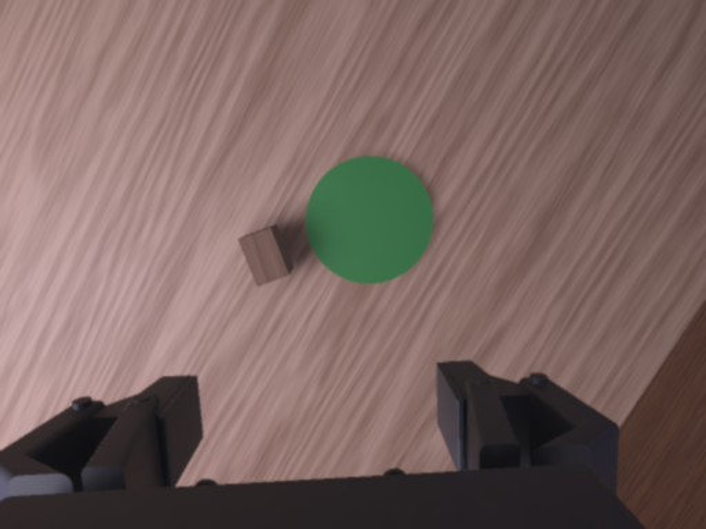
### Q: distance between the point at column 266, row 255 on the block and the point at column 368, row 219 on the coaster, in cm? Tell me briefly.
Just about 8.4 cm.

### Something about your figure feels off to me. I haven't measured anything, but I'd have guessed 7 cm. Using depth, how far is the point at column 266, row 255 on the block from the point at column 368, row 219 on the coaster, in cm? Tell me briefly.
~8.4 cm

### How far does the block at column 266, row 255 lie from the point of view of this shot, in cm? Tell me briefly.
Looks like 33.7 cm.

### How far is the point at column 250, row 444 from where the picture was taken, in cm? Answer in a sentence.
I'd estimate 39.5 cm.

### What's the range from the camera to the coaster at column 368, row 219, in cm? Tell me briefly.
Roughly 36.6 cm from the viewpoint.

